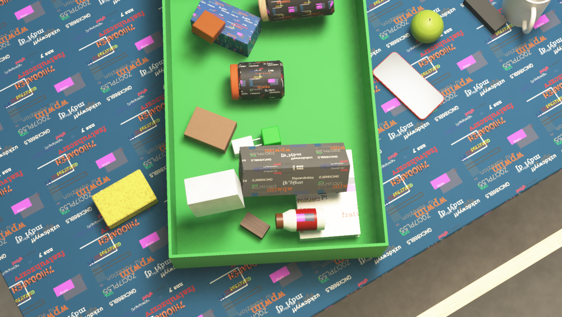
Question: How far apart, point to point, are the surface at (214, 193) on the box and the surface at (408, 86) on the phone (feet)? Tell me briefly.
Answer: 1.6 feet or so.

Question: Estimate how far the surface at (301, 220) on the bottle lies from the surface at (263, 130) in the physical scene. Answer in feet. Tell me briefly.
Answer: roughly 0.7 feet

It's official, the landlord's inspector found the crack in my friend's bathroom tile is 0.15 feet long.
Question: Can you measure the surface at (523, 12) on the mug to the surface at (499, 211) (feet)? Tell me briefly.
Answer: Somewhere around 2.8 feet.

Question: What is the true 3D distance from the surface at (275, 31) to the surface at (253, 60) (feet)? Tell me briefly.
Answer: About 0.3 feet apart.

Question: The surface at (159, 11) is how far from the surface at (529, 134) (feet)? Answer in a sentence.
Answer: They're about 2.6 feet apart.

